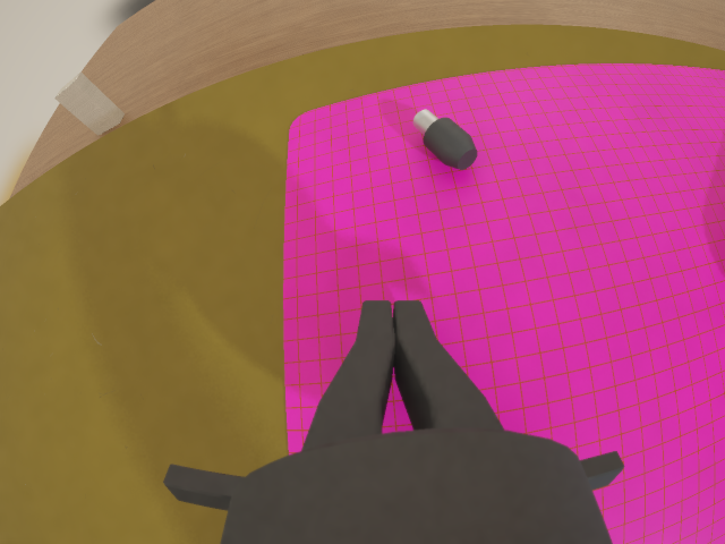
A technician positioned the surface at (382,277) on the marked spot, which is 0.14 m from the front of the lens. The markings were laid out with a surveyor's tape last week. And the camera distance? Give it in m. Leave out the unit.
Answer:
0.14
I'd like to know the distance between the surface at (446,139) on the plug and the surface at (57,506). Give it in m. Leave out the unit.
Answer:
0.344
